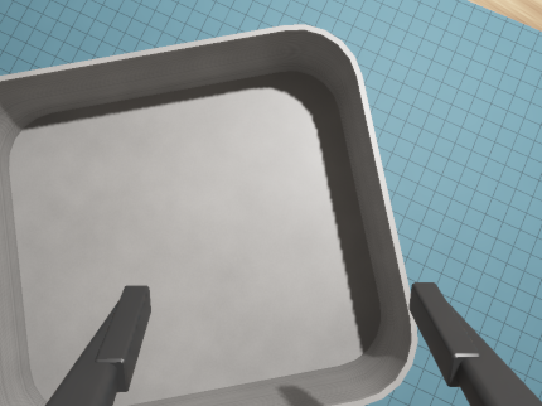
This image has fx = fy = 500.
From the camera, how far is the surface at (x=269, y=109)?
approx. 31.1 centimeters
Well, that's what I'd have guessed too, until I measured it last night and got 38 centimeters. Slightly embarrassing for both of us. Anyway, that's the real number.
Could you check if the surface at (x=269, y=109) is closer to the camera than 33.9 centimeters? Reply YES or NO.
NO
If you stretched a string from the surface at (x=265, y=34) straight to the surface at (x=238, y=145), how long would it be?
approx. 9.7 centimeters
